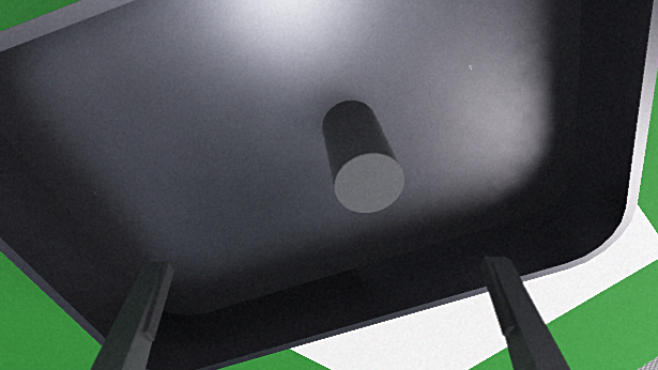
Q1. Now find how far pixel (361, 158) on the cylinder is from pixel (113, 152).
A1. 12.5 cm

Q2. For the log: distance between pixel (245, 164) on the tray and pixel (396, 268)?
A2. 11 cm

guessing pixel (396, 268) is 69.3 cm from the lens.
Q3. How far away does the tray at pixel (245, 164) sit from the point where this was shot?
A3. 20.6 cm

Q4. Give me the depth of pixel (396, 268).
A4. 24.4 cm

